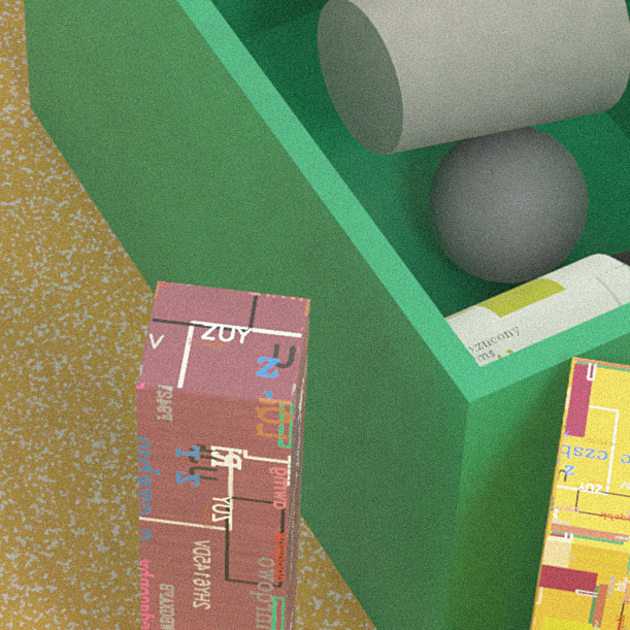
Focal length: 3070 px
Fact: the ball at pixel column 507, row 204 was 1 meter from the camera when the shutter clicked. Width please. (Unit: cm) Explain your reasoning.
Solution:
Distance ≈ 100.0 cm (from the question)
Edges: (431, 222), (587, 191)
Span in the image = √((587 - 431)² + (222 - 191)²) = 159 px
Real span = distance × span in the image / focal length = 100.0 × 159 / 3070 = 5.2 cm
